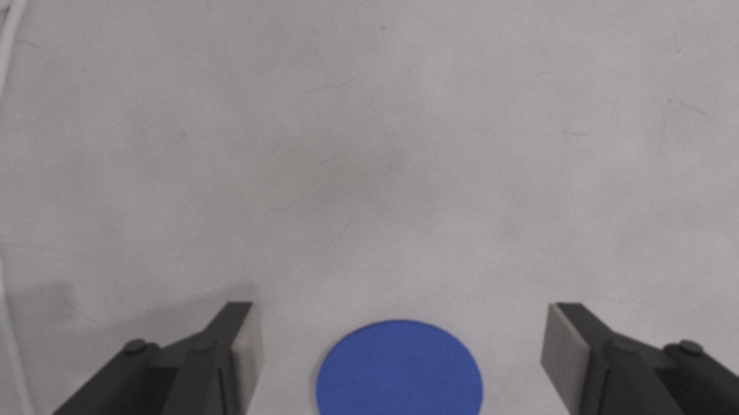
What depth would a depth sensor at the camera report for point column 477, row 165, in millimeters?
212 millimeters
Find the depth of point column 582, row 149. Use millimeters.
209 millimeters
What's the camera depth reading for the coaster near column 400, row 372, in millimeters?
244 millimeters
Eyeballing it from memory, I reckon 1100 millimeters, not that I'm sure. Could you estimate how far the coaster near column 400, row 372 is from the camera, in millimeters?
244 millimeters
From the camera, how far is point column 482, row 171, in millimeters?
213 millimeters
